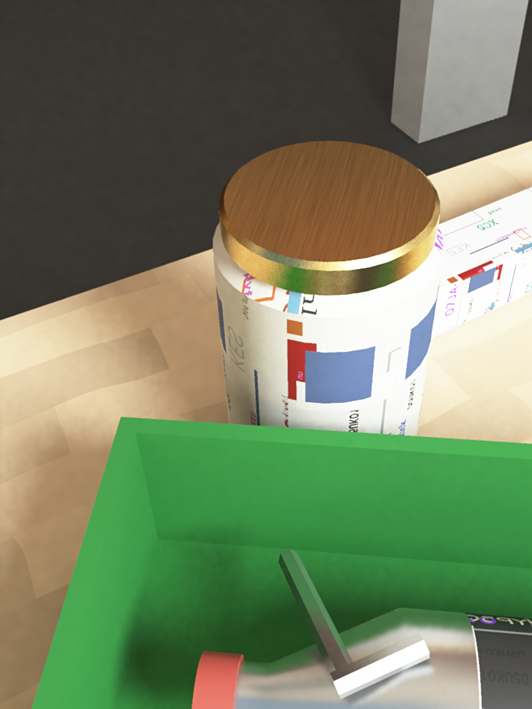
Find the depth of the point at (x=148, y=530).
roughly 13.8in
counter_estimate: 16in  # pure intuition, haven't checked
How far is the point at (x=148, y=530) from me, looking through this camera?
roughly 13.8in
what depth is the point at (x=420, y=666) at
roughly 10in
